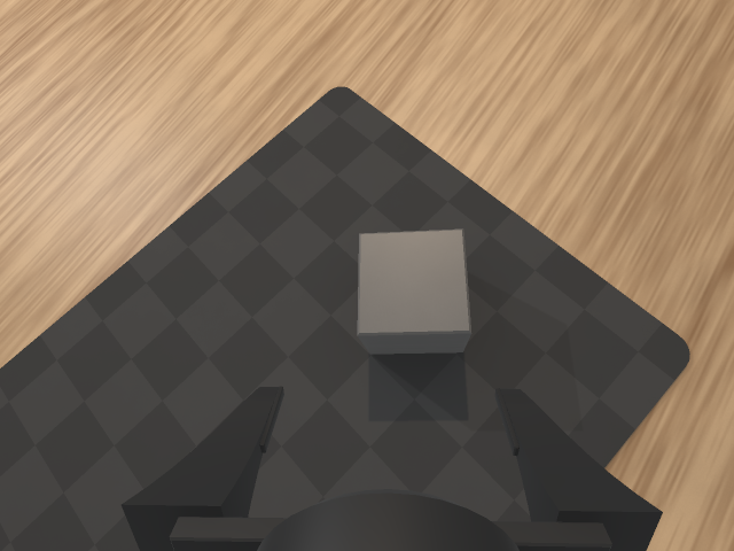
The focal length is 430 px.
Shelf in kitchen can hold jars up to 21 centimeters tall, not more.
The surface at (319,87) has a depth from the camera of 37 centimeters.
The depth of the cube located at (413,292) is 23 centimeters.
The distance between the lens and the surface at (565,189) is 31 centimeters.
